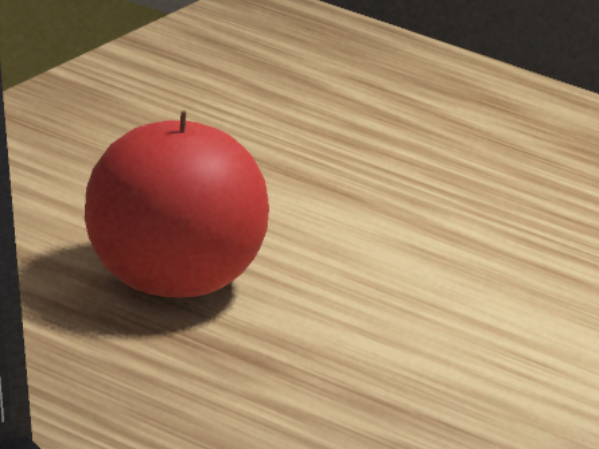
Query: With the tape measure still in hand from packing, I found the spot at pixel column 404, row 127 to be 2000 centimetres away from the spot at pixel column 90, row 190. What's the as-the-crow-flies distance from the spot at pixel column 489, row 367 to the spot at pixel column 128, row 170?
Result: About 18 centimetres.
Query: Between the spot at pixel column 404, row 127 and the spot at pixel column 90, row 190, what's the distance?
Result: About 26 centimetres, going by the photo. Is 2000 centimetres a typo?
